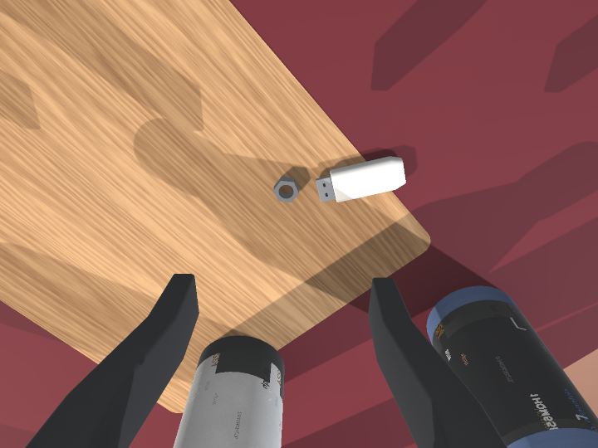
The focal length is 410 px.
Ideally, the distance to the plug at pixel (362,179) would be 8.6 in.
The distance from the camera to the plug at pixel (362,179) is 9.1 in.
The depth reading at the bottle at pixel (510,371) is 8.4 in.
